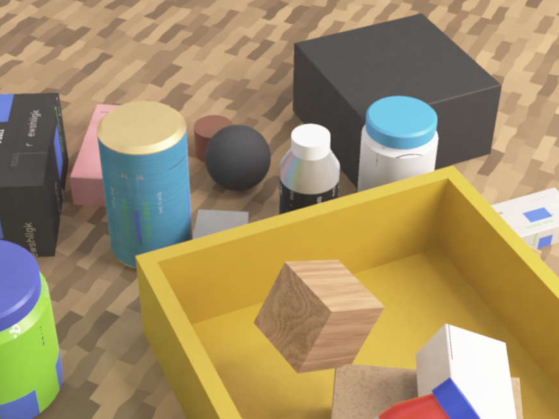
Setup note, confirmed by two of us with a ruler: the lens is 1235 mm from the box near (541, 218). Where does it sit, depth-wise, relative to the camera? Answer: 1235 mm.
